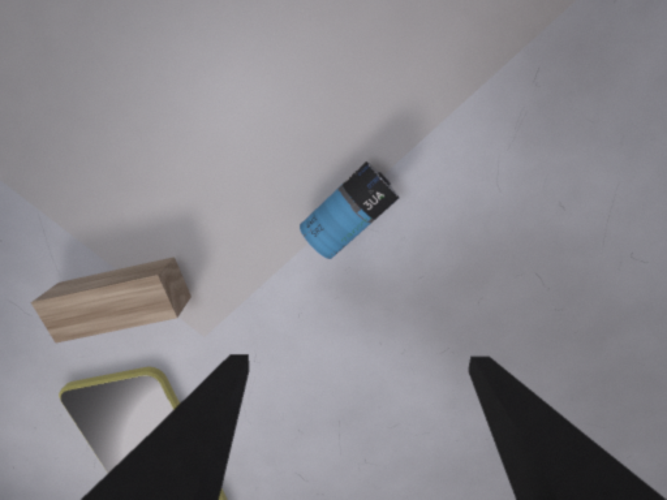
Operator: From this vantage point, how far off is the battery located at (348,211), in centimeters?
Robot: About 19.8 centimeters.
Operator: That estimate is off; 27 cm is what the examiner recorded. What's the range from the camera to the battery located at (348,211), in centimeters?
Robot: 27 centimeters.
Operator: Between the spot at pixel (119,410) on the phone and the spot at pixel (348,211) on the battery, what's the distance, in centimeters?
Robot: About 29.5 centimeters.
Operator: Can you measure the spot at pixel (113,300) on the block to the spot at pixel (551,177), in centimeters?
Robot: About 34.4 centimeters.
